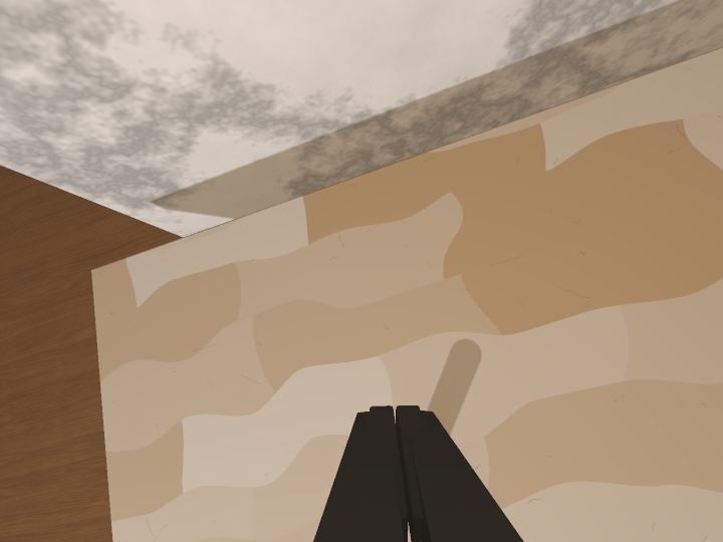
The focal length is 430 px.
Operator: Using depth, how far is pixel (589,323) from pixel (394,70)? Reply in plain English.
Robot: It's about 11.3 in.
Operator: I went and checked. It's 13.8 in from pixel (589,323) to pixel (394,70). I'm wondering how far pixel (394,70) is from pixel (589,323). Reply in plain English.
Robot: 13.8 in, as you mentioned.
